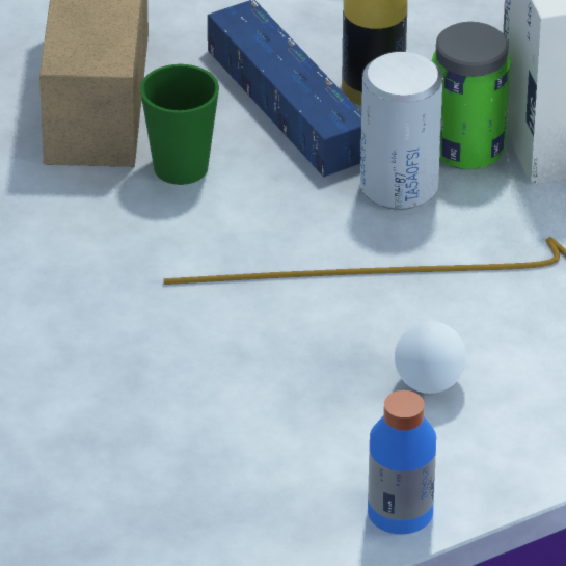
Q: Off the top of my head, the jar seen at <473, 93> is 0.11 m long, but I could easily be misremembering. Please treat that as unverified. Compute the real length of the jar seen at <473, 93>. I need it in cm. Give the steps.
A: Distance from the camera ≈ 312.3 cm
Edge pixels: (471, 22), (471, 168)
Size in the image = 168 - 22 = 146 px
Focal length ≈ 3710 px
True size = distance from the camera × size in the image / focal length = 312.3 × 146 / 3710 = 12.3 cm
